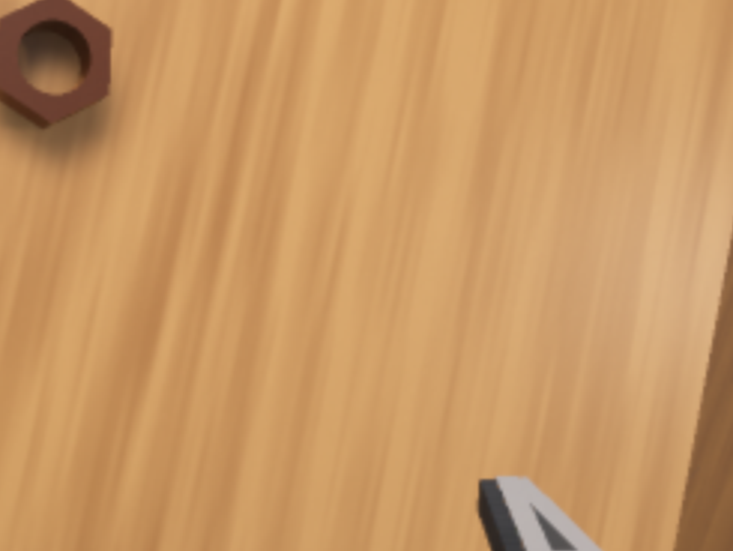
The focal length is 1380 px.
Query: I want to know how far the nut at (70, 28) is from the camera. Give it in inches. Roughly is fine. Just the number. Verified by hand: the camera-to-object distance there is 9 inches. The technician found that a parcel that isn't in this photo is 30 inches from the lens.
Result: 9
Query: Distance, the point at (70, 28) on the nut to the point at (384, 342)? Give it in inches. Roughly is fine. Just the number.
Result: 3
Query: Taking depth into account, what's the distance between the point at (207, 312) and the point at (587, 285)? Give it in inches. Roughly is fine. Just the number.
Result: 3
